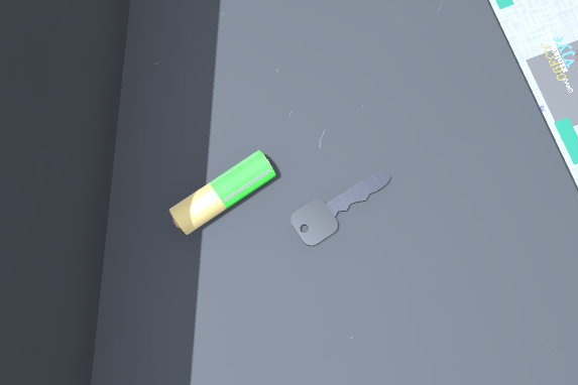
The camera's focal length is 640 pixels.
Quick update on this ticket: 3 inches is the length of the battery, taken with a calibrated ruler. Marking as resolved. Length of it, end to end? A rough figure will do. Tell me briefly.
3 inches, going by the figure you gave.
